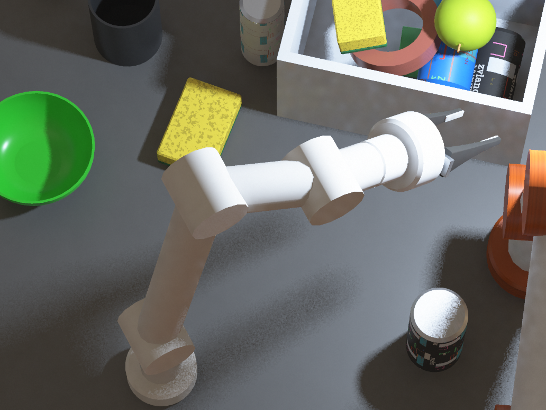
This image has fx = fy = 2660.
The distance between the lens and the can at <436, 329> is 3.01 metres.
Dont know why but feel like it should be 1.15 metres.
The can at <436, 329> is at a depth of 3.01 metres.
